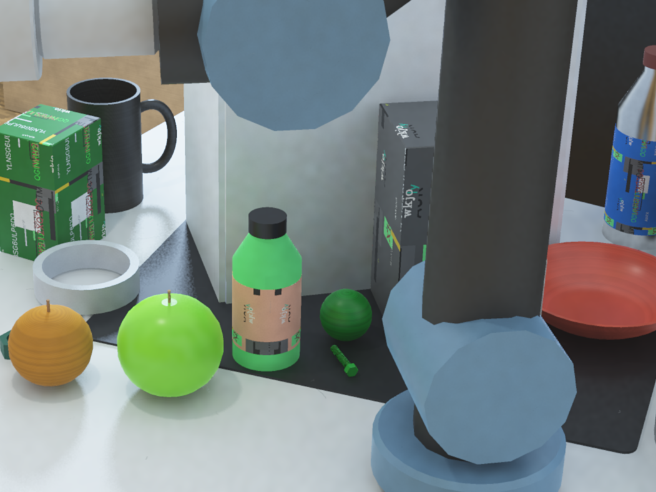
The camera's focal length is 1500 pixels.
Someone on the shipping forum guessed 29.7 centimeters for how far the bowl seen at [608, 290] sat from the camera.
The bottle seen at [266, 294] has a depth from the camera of 115.7 centimeters.
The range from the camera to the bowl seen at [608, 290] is 131.5 centimeters.
